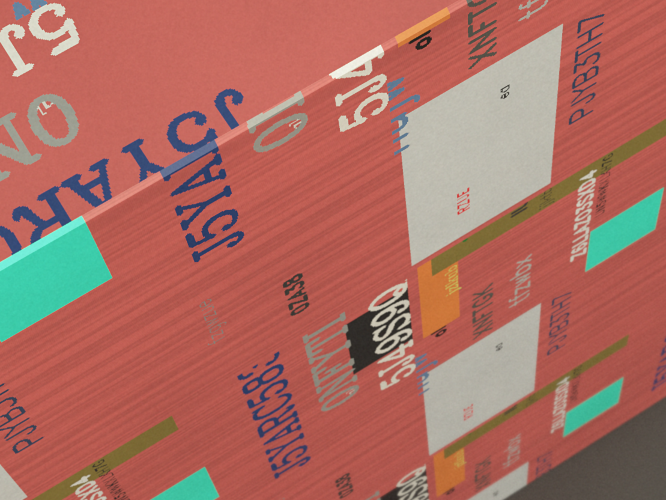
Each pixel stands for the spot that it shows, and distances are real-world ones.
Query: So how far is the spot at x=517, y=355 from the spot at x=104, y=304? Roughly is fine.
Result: 0.16m
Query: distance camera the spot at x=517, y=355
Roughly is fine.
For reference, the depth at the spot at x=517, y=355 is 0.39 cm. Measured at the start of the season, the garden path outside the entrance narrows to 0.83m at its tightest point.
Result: About 0.39m, going by the photo. Is 0.39 cm a typo?
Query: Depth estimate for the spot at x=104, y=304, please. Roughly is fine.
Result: 0.26m
